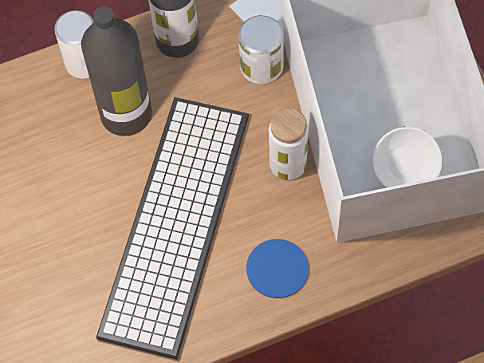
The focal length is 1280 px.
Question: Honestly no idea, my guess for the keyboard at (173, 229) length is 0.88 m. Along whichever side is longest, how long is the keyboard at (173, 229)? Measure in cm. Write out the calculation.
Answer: Distance from the camera: about 204.9 cm
Endpoints: (136, 349), (208, 105)
Apparent span = sqrt((208 - 136)^2 + (349 - 105)^2) = 254 px
True span = distance from the camera * apparent span / focal length = 204.9 * 254 / 1280 = 40.7 cm
